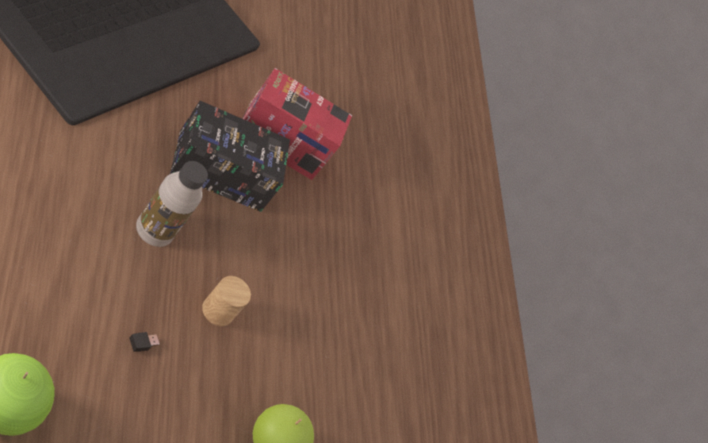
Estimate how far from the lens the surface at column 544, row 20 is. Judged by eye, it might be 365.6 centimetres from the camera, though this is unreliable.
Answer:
327 centimetres
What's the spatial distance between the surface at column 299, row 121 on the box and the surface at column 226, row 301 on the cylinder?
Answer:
28.8 centimetres
